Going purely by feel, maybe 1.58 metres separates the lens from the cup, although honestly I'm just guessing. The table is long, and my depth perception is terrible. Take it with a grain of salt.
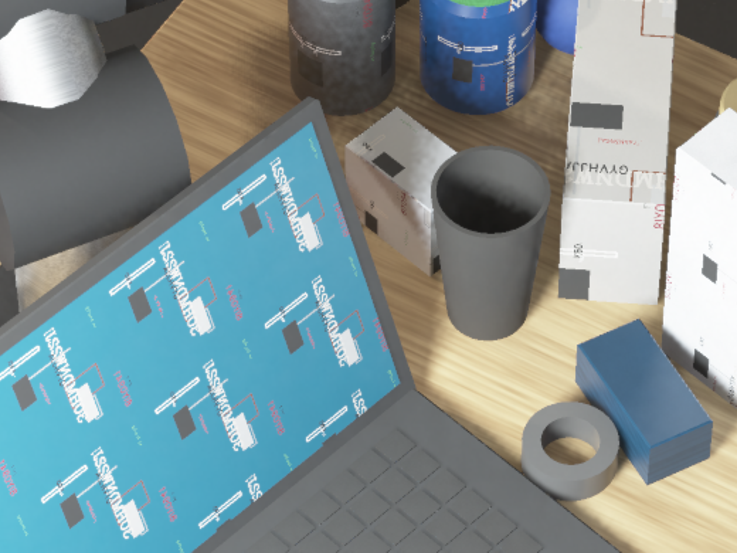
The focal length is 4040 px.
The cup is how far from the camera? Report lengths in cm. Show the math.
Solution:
True span ≈ 5.5 cm
Edges: (438, 243), (540, 243)
Apparent span = 540 - 438 = 102 px
Depth = focal length * true span / apparent span = 4040 * 5.5 / 102 = 217.8 cm
